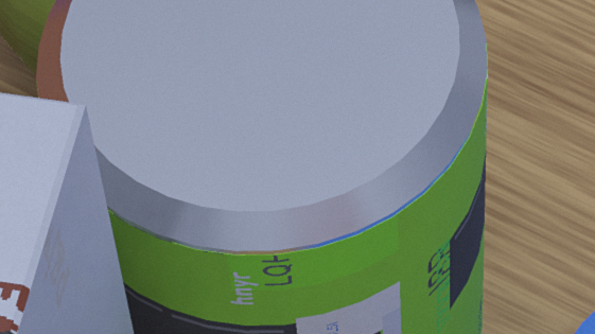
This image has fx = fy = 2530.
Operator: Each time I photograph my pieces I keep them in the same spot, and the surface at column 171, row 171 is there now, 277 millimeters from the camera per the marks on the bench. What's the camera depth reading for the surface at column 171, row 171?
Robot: 277 millimeters.
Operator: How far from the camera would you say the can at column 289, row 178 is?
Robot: Approximately 276 millimeters.
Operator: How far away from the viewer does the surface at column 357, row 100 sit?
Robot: Approximately 281 millimeters.
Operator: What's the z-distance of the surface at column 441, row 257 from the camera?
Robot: Approximately 294 millimeters.
